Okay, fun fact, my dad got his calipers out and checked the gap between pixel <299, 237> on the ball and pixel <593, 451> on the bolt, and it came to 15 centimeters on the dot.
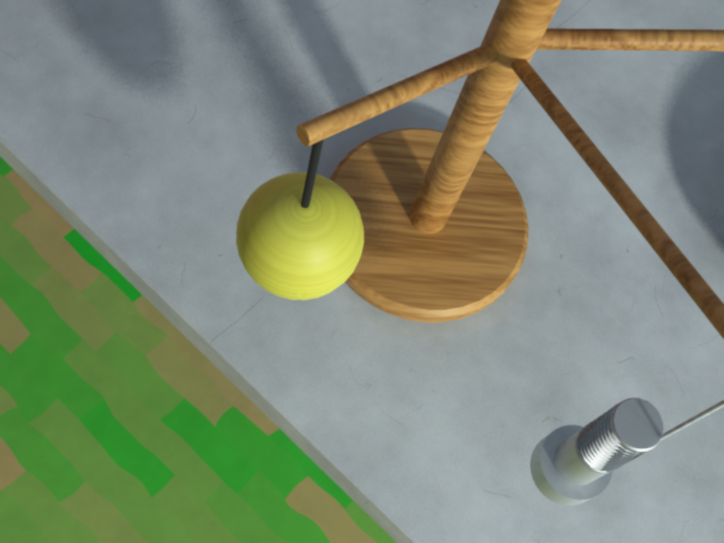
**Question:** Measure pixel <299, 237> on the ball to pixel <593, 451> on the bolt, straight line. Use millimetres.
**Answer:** 150

